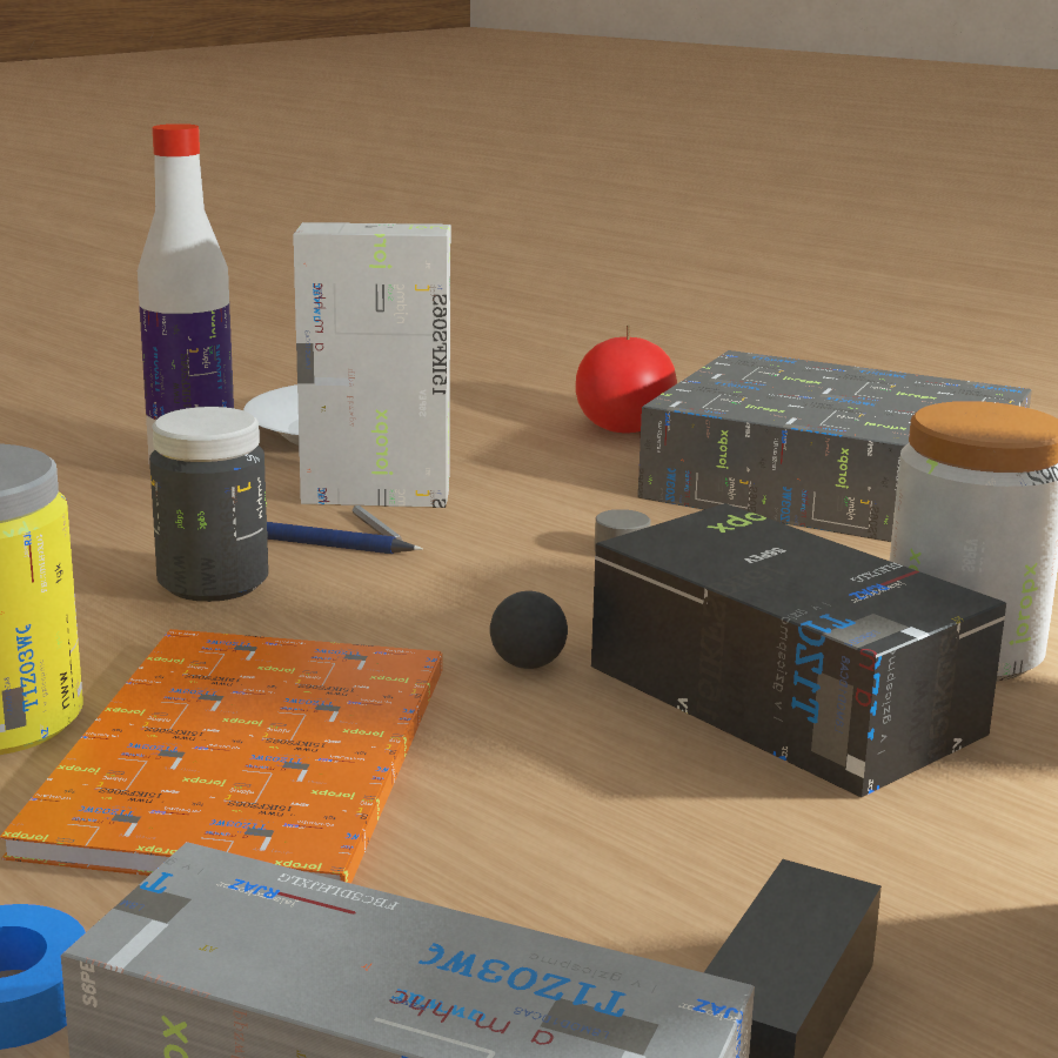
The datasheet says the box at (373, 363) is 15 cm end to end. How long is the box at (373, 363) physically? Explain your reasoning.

Real span ≈ 15.0 cm (as stated)
Answer: 15.0 cm
